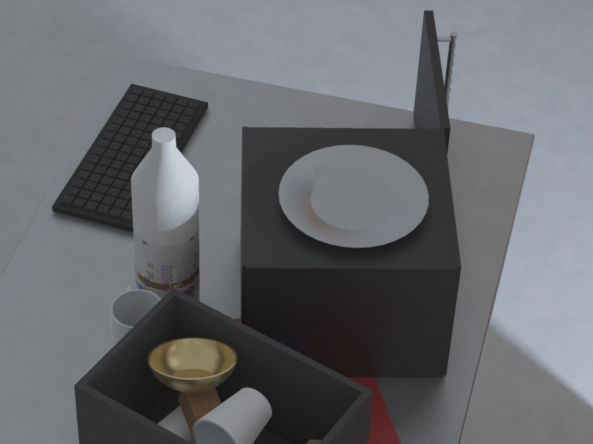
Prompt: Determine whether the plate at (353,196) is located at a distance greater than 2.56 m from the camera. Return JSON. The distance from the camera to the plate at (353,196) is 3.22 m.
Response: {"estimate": true}

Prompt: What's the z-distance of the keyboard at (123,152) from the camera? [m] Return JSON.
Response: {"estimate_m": 3.7}

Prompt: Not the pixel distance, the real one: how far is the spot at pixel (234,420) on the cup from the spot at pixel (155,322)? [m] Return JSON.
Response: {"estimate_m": 0.28}

